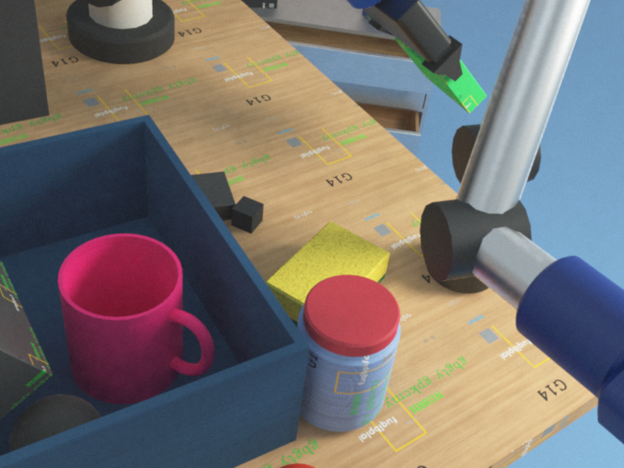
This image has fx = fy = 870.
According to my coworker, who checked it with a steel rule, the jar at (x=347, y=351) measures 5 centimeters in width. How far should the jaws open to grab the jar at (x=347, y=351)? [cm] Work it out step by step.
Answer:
Real span ≈ 5.0 cm (as stated)
Answer: 5.0 cm
